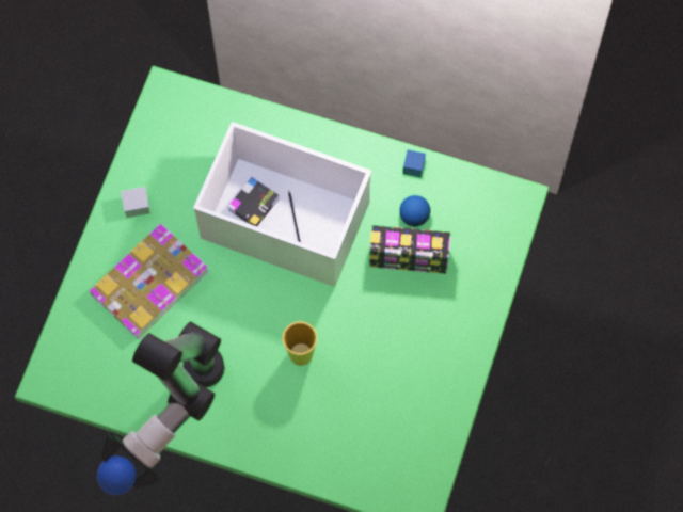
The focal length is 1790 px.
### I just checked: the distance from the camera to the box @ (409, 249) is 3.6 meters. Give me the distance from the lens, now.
3.6 meters.

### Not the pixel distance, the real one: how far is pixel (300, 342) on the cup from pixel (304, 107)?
1.11 meters.

